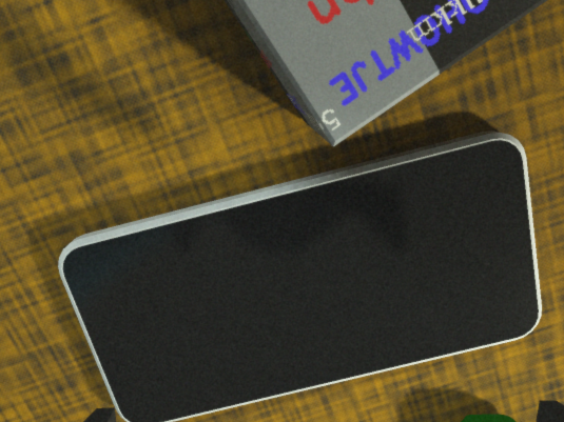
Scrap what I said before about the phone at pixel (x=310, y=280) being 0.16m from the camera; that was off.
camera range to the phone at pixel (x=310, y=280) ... 0.149m
